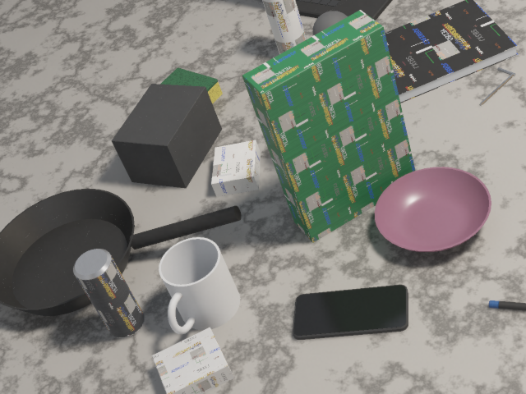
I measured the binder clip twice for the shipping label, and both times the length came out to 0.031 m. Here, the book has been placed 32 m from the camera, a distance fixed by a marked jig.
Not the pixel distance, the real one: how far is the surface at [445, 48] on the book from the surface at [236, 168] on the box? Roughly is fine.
0.4 m

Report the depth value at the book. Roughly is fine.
It looks closer to 1.6 m, so I'd double-check that 32 m.

